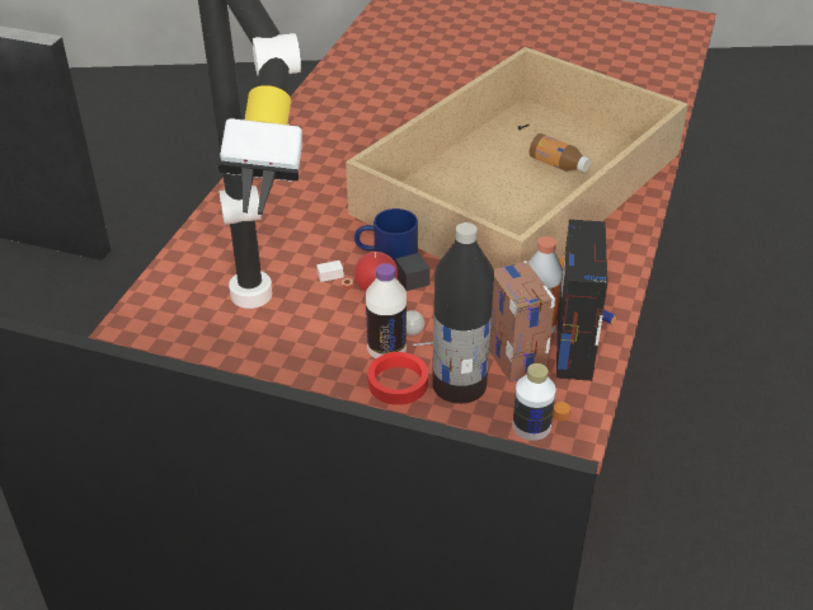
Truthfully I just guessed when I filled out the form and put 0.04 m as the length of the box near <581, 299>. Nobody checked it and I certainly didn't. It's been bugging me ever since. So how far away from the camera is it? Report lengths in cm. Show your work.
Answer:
True span: about 25.5 cm
Endpoints: (572, 379), (591, 222)
Span in the image = sqrt((591 - 572)^2 + (379 - 222)^2) = 158 px
Focal length: about 1060 px
Distance from the camera = focal length * true span / span in the image = 1060 * 25.5 / 158 = 171.1 cm
